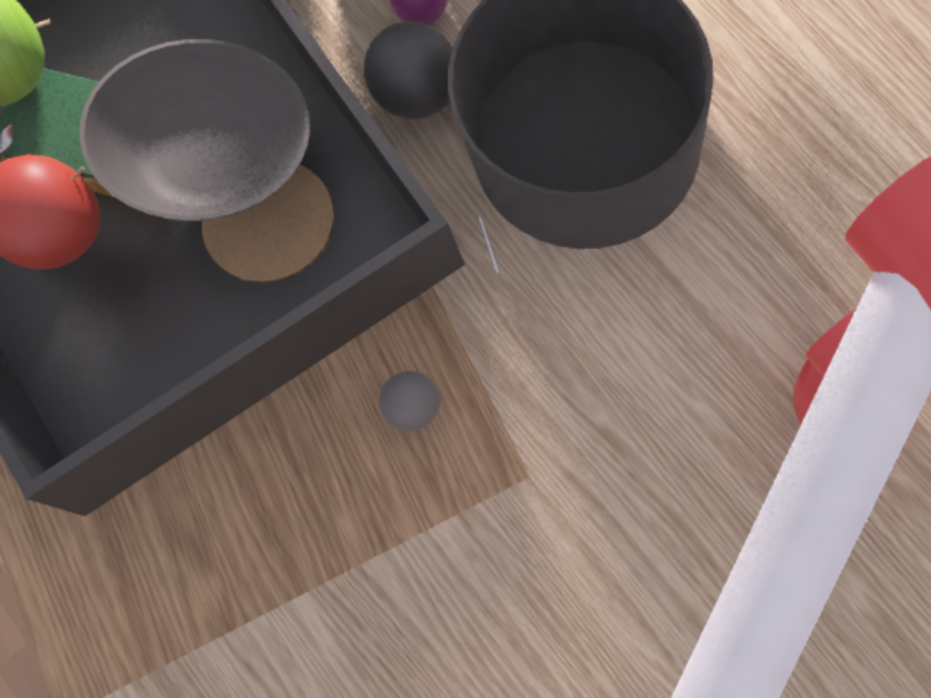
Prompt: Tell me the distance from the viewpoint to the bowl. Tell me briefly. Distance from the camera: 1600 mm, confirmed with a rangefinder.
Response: That's 1600 mm.

